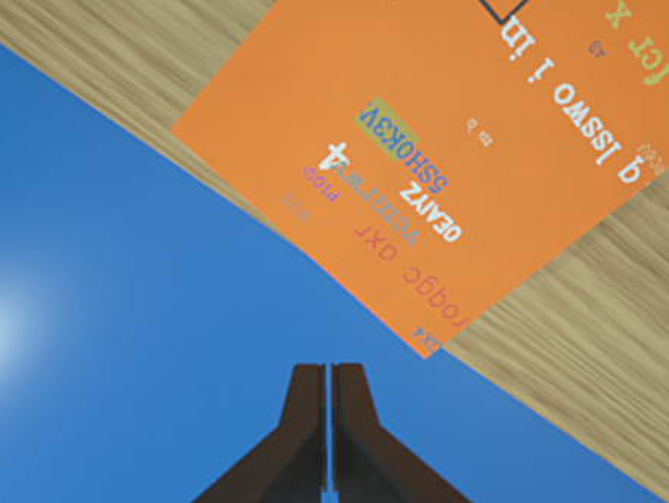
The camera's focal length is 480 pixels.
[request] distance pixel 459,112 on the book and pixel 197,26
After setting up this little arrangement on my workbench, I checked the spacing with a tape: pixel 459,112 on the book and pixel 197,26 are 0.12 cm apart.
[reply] 0.12 cm can't be right. It looks like about 0.121 m.
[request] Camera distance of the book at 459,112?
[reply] 0.187 m from the camera.
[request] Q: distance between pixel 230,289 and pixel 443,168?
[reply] Just about 0.132 m.
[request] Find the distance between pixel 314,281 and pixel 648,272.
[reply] About 0.175 m apart.
